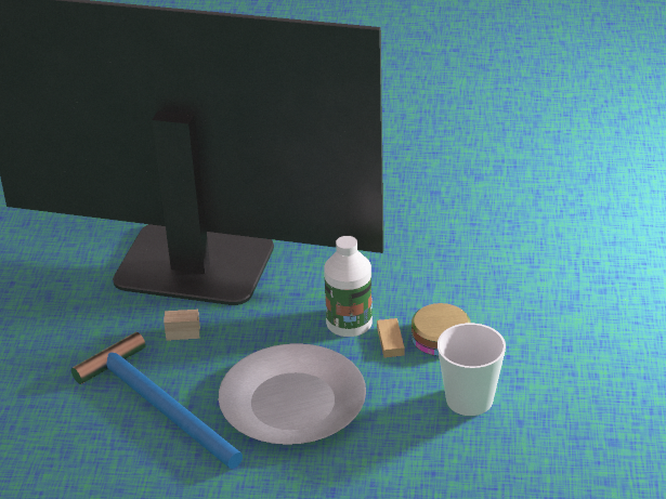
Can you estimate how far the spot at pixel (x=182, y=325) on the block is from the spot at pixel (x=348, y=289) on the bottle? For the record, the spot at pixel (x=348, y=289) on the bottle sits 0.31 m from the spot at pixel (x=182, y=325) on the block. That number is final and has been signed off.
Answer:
0.31 m
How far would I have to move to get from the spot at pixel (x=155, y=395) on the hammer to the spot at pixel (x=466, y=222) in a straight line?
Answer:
Roughly 0.77 m
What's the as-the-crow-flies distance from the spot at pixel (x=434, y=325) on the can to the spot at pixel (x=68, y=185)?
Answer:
Roughly 0.75 m
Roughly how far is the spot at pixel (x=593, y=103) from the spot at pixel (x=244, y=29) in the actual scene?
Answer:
Roughly 1.07 m
